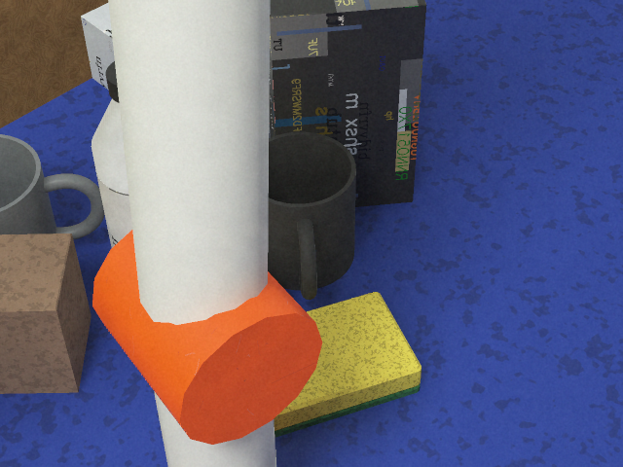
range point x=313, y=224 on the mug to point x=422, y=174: 15.2 centimeters
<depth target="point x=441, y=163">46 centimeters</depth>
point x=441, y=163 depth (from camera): 46 centimeters
